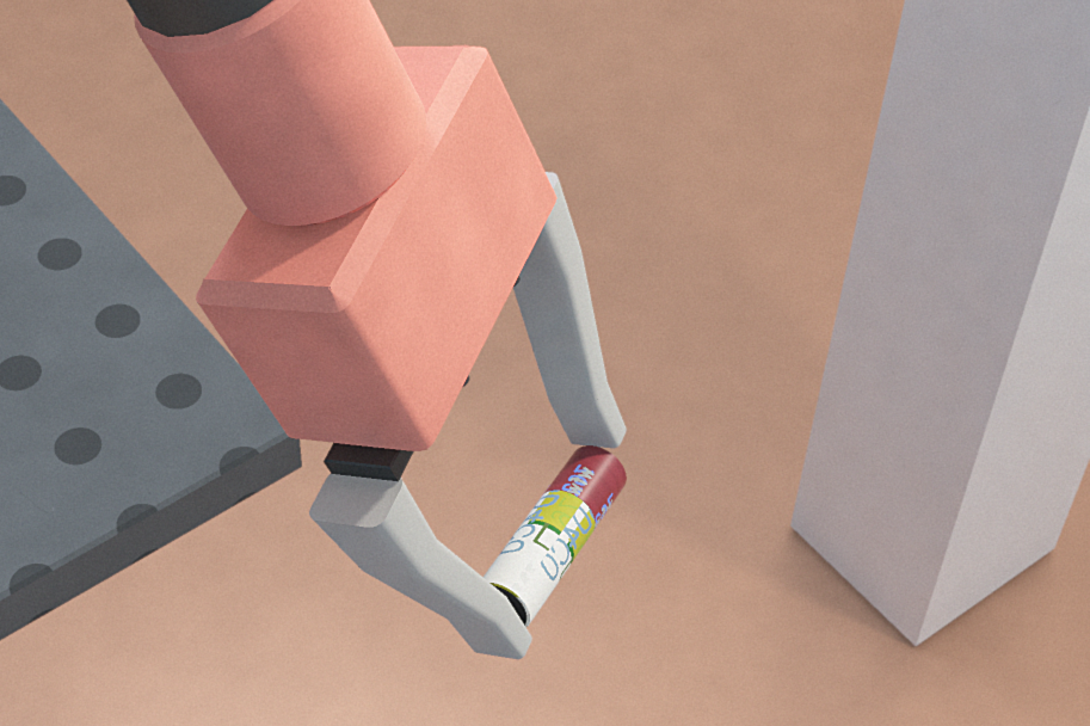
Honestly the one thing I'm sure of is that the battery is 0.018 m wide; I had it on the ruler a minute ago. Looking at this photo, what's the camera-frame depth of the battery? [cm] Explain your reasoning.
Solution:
Actual size: about 1.8 cm (as stated)
Edge pixels: (530, 512), (580, 548)
Size in pixels = sqrt((580 - 530)^2 + (548 - 512)^2) = 62 px
Focal length: about 2130 px
Depth = focal length * actual size / size in pixels = 2130 * 1.8 / 62 = 61.8 cm
